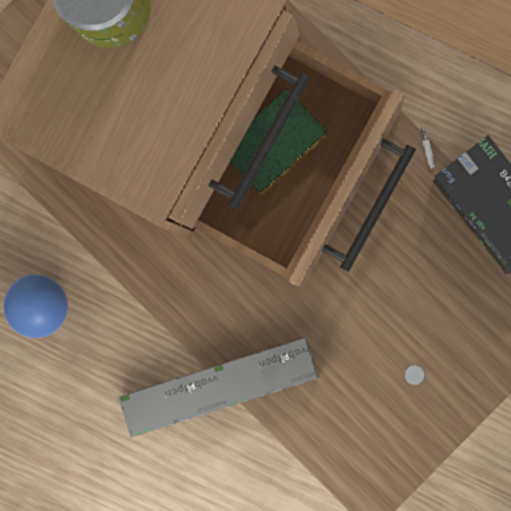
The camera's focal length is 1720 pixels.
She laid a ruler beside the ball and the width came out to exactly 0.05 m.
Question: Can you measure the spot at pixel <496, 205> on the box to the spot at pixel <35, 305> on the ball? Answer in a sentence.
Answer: I get 0.38 m.

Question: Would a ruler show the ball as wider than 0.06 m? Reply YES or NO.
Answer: NO

